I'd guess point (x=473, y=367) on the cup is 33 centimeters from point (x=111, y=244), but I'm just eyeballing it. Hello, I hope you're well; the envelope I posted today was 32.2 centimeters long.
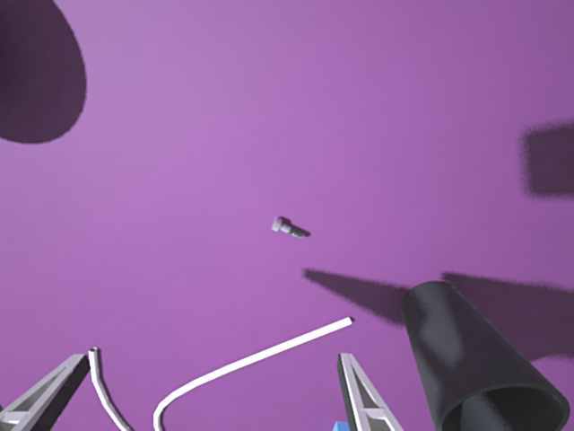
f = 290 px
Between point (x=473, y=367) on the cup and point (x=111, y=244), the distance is 24.6 centimeters.
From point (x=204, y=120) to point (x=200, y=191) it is 4.7 centimeters.
